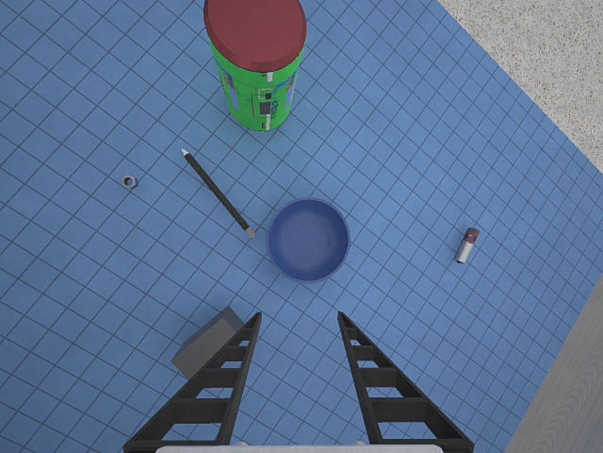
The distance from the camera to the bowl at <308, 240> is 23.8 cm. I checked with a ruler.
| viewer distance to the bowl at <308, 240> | 23.8 cm. |
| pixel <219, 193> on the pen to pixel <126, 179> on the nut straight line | 8.5 cm. |
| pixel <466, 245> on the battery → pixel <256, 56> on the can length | 28.8 cm. |
